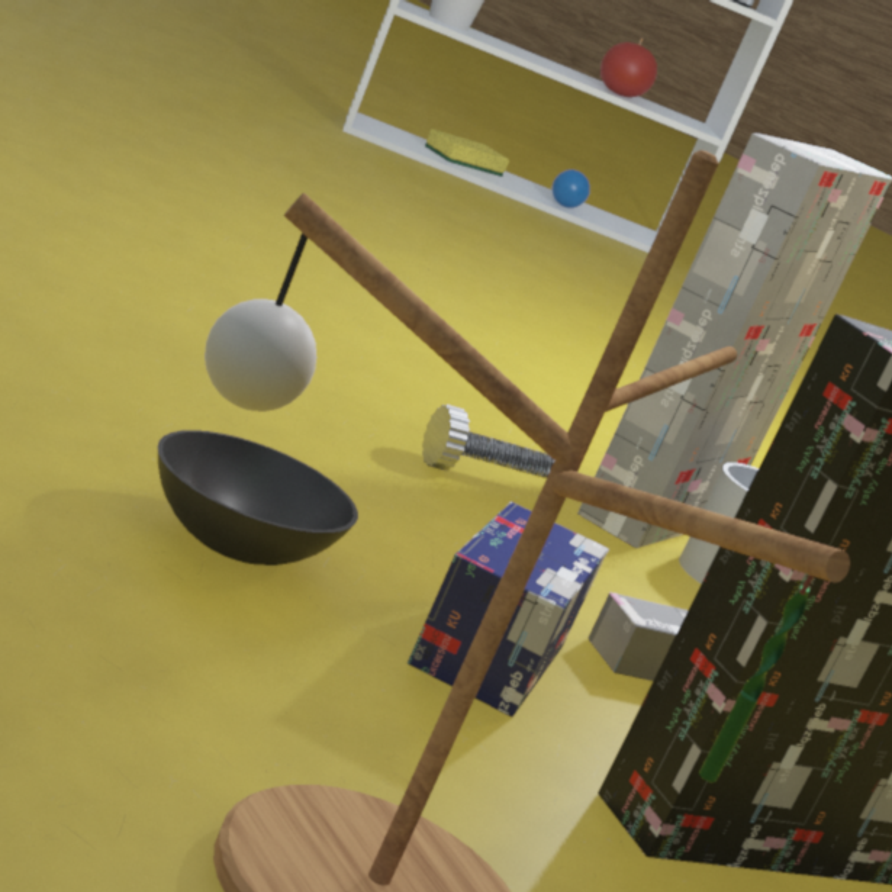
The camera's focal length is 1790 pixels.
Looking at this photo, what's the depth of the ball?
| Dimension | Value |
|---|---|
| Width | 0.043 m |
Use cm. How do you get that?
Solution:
True size = 4.3 cm (from the question)
Endpoints: (205, 355), (315, 355)
Size in pixels = 315 − 205 = 110 px
Distance from the camera = focal length × true size / size in pixels = 1790 × 4.3 / 110 = 70.0 cm
